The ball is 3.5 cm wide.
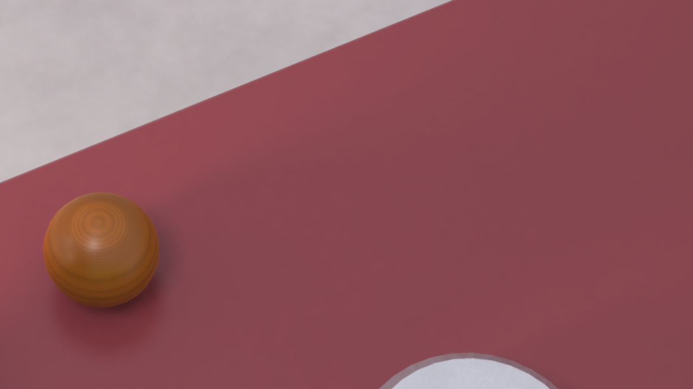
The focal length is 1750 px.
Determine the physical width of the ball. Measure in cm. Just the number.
3.5
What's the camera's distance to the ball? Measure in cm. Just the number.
52.7
